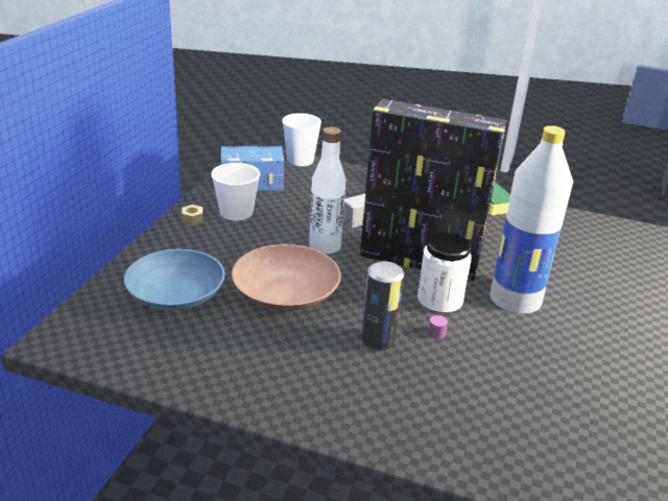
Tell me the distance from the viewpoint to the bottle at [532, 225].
~1.157 metres.

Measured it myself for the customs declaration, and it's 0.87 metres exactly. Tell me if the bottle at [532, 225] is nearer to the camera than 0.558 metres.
No.

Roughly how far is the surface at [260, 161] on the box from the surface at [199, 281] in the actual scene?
~0.273 metres.

